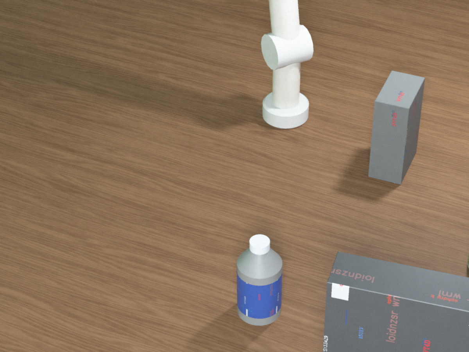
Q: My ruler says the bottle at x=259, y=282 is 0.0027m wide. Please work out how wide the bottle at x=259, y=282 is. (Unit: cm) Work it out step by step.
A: 0.0027m can't be right, so I'll go by the picture.
Depth ≈ 167.4 cm
Endpoints: (237, 280), (281, 280)
Apparent size = 281 − 237 = 44 px
Focal length ≈ 1120 px
Actual size = depth × apparent size ÷ focal length = 167.4 × 44 ÷ 1120 = 6.6 cm
